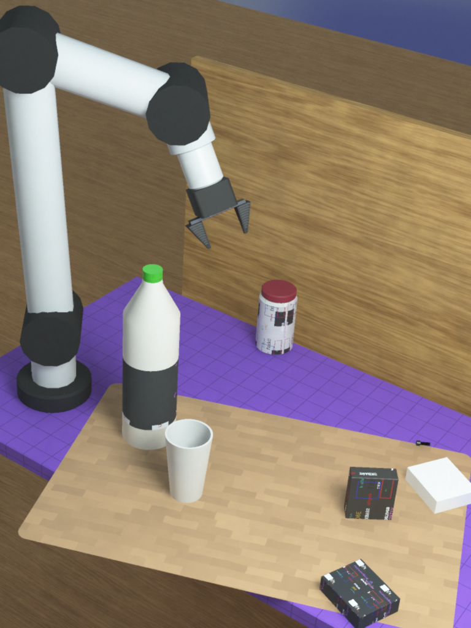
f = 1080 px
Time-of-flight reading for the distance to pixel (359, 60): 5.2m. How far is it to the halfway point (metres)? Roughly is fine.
2.6
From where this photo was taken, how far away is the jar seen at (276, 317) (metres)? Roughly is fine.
1.7
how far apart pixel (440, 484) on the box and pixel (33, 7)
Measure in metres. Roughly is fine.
0.8
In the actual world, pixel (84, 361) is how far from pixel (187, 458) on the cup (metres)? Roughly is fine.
0.4
